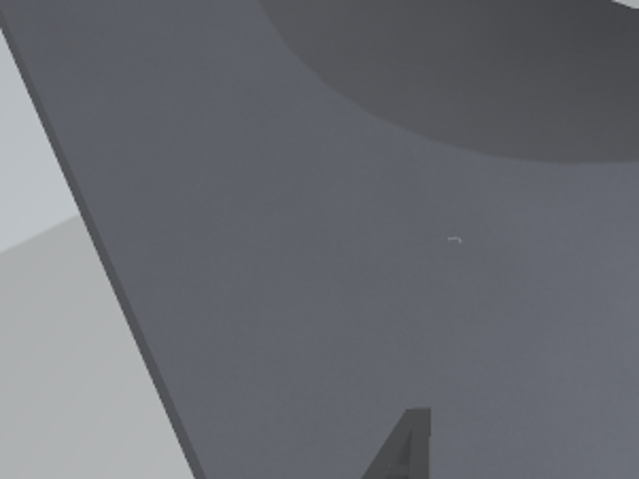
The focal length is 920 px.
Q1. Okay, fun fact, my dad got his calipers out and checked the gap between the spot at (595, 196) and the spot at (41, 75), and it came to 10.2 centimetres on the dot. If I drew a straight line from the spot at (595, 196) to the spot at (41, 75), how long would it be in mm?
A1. 102

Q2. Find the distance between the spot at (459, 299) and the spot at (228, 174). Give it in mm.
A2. 45

